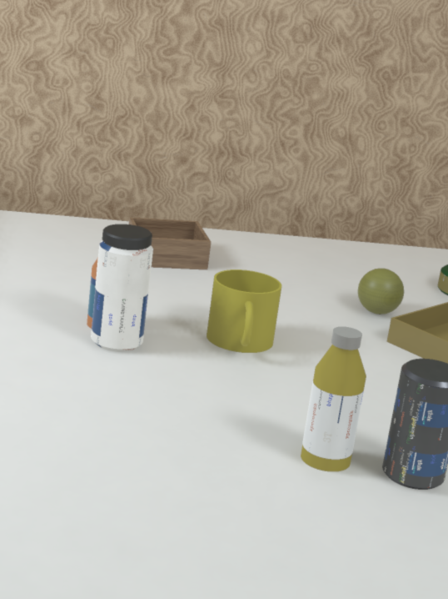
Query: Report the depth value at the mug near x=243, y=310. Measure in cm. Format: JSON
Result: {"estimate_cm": 144.2}
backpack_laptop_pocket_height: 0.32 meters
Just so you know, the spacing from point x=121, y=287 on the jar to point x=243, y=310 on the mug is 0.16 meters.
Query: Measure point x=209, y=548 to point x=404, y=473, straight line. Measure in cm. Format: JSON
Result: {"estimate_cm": 24.5}
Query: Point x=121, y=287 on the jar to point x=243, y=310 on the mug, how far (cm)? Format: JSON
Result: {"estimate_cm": 16}
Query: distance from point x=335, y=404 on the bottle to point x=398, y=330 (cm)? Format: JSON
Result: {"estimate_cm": 39.5}
